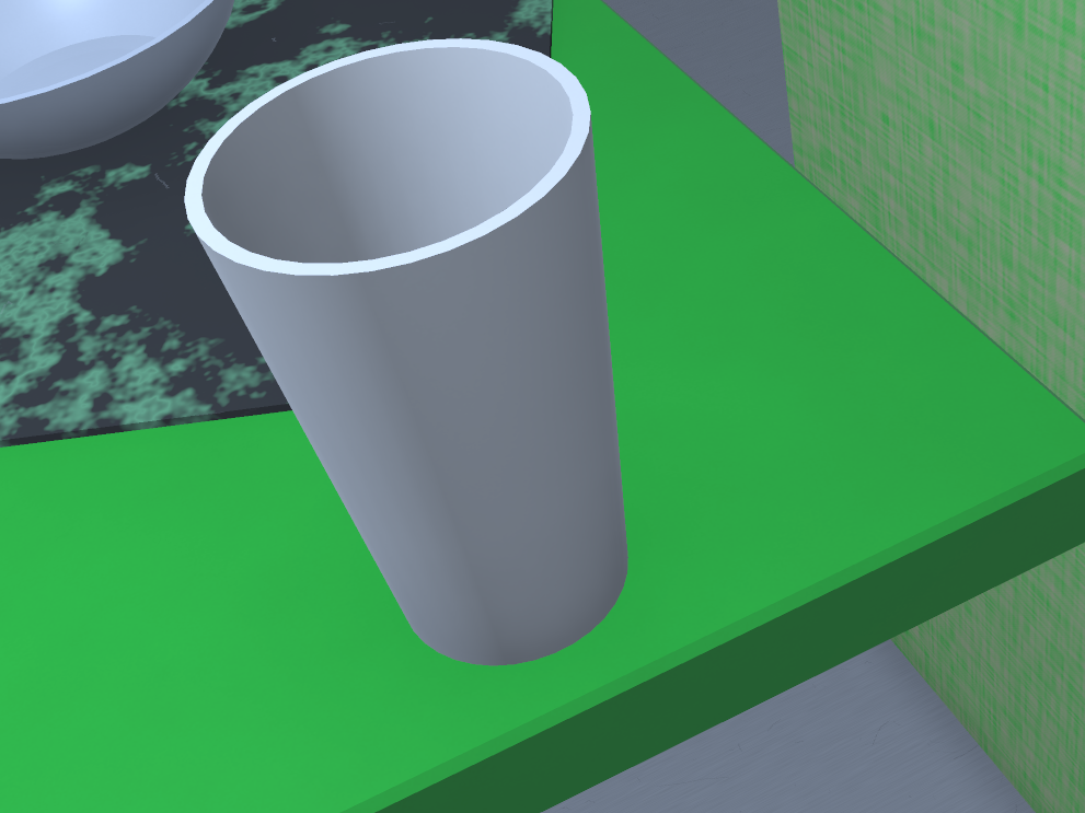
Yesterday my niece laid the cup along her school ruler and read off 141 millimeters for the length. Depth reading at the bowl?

659 millimeters

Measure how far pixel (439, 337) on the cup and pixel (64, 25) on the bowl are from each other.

425 millimeters

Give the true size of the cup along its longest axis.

141 millimeters

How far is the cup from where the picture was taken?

300 millimeters

